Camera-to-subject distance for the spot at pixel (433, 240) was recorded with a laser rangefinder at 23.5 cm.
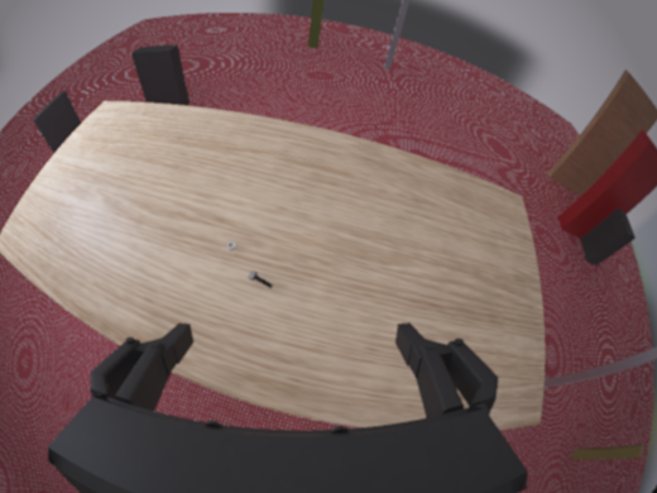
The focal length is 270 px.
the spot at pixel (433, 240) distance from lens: 23.5 cm
